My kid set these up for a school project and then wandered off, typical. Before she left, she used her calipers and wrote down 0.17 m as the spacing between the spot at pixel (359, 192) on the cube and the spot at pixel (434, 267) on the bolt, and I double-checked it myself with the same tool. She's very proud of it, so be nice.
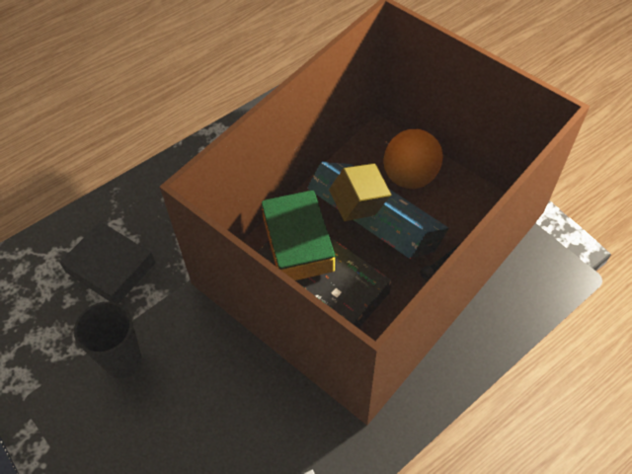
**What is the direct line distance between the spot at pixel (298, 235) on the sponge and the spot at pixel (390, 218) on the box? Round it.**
About 0.12 m

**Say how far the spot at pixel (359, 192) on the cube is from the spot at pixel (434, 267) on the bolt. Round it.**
0.17 m

